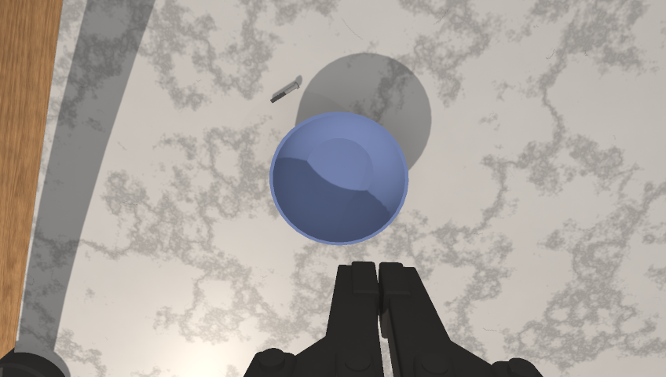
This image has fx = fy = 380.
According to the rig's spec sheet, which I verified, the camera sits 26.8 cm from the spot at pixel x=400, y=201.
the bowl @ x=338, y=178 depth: 29.2 cm
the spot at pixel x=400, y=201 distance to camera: 26.8 cm
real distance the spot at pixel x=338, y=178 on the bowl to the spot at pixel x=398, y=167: 4.8 cm
